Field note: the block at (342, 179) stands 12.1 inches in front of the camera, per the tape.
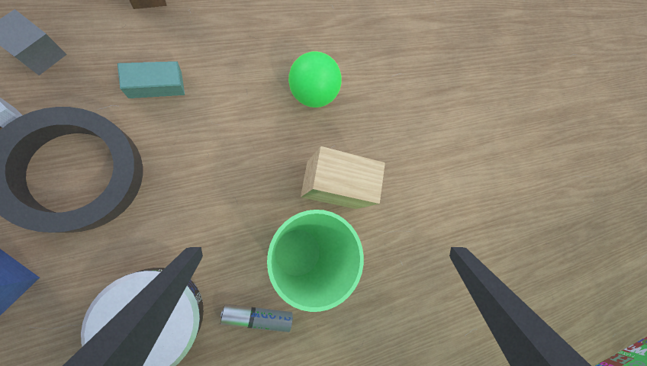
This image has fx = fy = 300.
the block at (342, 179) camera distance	12.1 inches
